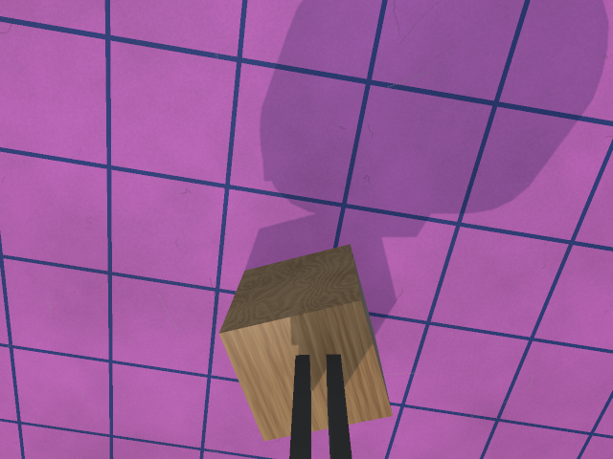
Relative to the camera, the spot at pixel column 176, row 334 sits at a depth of 16 cm.
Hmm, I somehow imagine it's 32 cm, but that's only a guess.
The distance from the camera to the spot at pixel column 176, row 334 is 16 cm.
